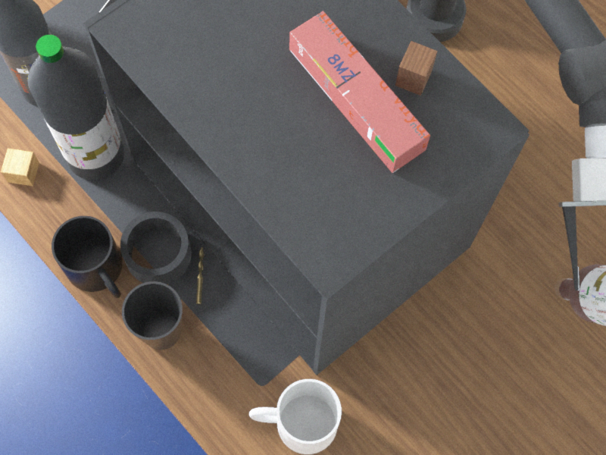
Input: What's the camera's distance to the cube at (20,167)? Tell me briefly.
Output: Roughly 1437 millimetres.
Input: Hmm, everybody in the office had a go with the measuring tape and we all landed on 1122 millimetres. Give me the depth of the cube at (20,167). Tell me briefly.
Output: The answer is 1122 millimetres.
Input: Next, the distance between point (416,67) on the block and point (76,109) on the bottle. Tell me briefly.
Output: It comes to 358 millimetres.
